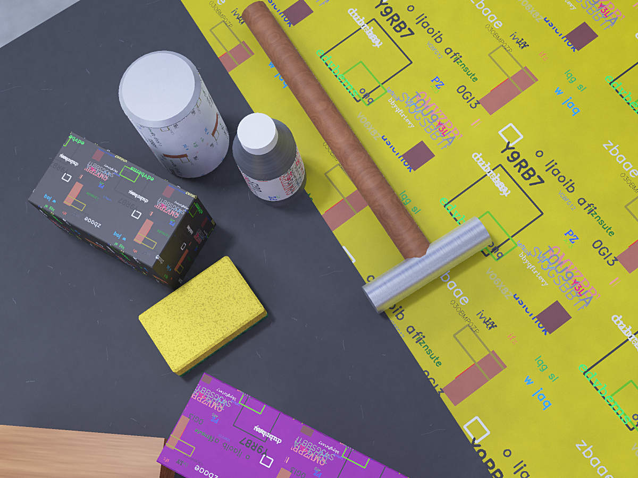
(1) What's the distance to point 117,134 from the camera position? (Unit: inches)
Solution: 38.2 inches
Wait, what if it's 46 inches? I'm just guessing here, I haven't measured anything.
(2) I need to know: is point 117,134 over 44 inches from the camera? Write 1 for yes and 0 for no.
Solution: 0
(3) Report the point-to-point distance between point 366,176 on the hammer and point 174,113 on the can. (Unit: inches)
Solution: 6.8 inches
